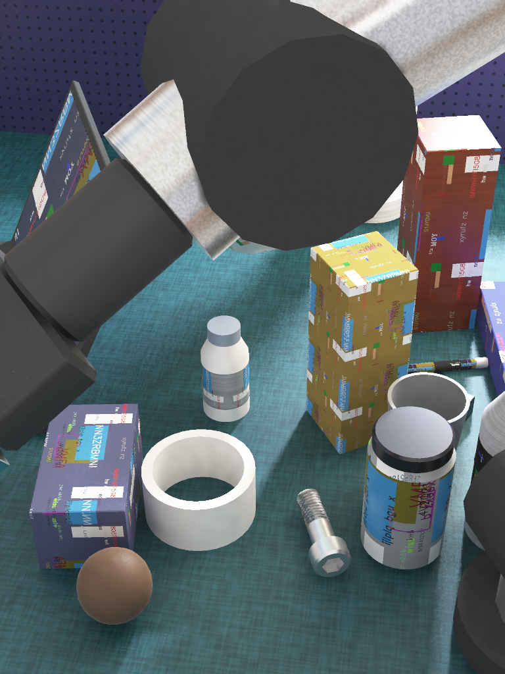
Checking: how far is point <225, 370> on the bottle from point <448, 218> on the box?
Around 0.267 m, point to point.

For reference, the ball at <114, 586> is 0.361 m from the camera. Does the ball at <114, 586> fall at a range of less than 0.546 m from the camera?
Yes.

